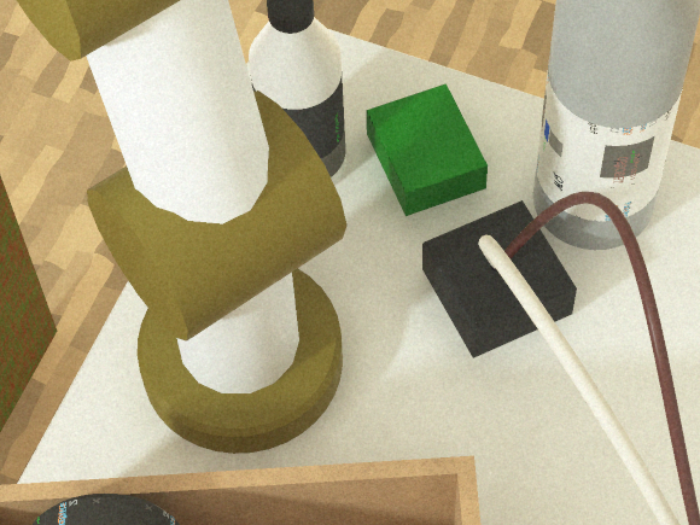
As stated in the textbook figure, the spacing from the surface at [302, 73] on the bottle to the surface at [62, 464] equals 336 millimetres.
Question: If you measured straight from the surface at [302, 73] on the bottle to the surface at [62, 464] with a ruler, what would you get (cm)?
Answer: 33.6 cm

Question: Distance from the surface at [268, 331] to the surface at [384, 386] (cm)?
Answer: 14.3 cm

